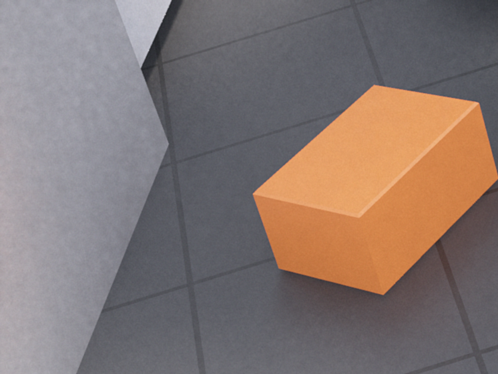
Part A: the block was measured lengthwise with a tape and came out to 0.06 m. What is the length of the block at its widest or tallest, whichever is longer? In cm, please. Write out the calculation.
Actual size: about 6.0 cm (given)
So the length is 6.0 cm.
